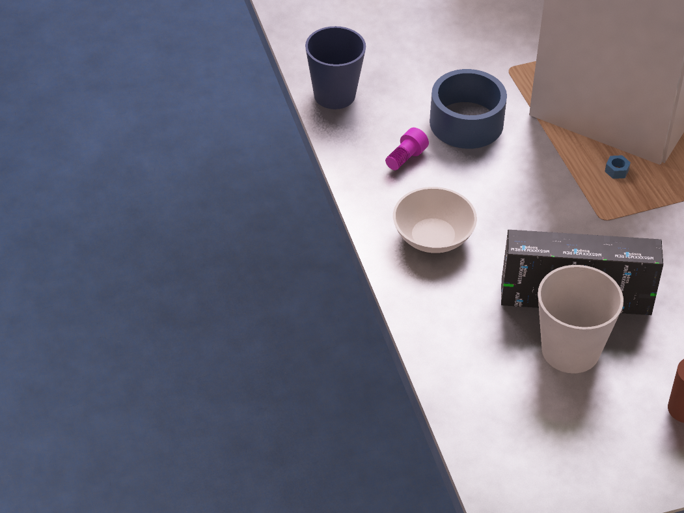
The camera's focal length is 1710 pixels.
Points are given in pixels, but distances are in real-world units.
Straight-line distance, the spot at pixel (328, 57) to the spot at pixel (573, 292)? 0.48 m
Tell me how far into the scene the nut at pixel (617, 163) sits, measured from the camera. 2.05 m
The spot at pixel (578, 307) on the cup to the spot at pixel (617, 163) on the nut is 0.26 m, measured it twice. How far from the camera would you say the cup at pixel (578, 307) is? 1.82 m
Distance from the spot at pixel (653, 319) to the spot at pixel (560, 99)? 0.32 m
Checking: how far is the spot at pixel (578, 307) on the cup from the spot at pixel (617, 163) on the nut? 0.26 m
